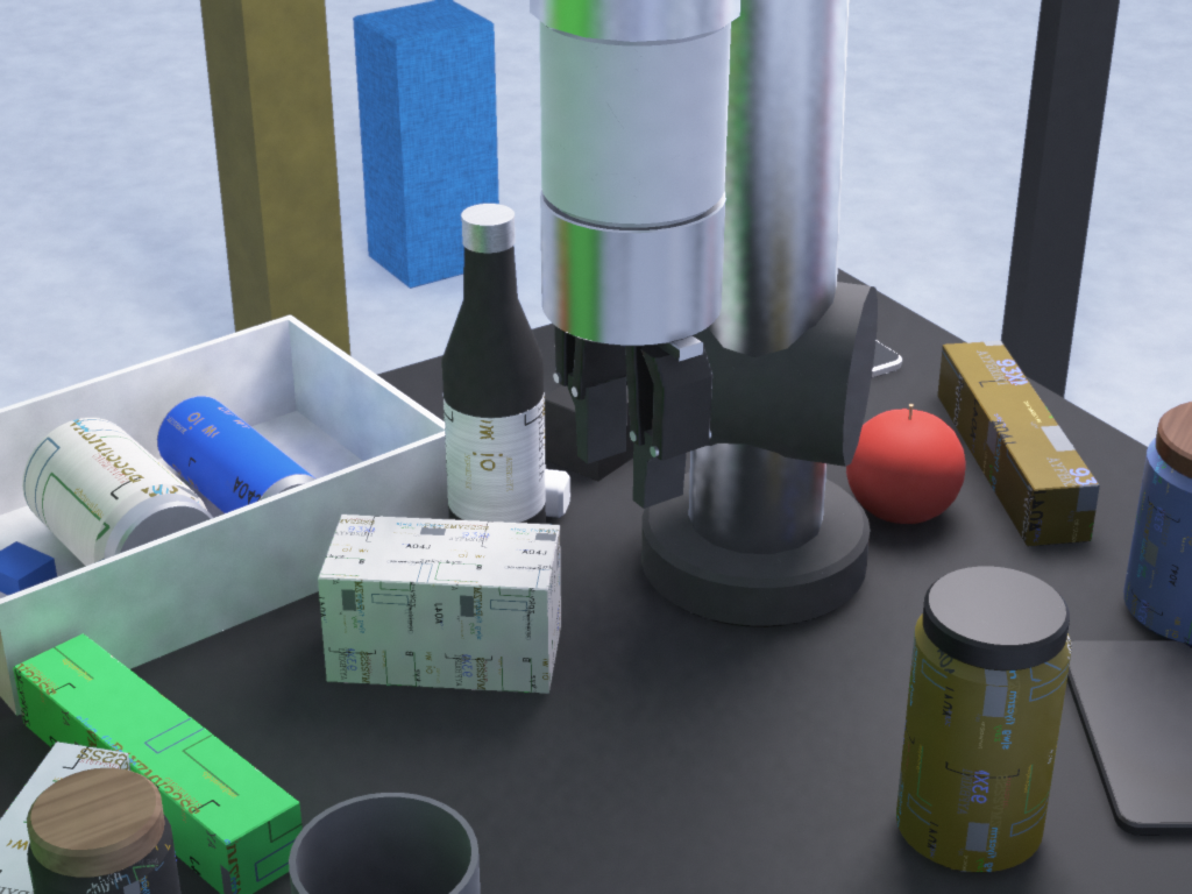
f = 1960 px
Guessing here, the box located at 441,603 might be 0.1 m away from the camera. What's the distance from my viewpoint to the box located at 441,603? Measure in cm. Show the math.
True span ≈ 13.5 cm
Edges: (319, 597), (560, 609)
Apparent span = √((560 − 319)² + (609 − 597)²) = 241 px
Depth = focal length × true span / apparent span = 1960 × 13.5 / 241 = 109.8 cm
